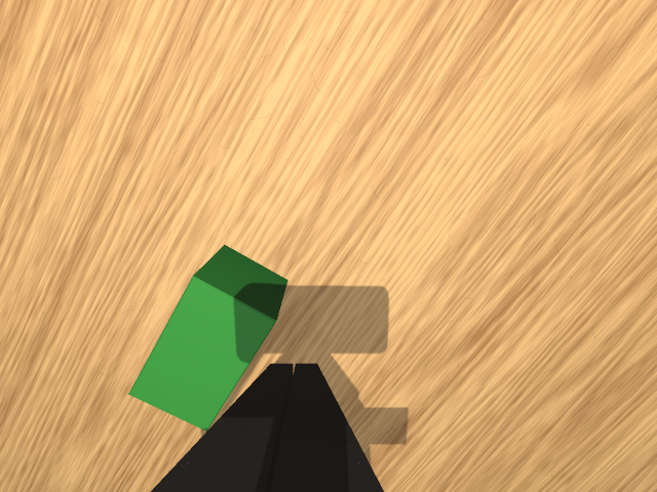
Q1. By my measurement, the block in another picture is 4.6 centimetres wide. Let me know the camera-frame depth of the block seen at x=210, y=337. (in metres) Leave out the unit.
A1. 0.205

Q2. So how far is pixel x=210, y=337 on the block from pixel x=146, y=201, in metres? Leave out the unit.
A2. 0.11

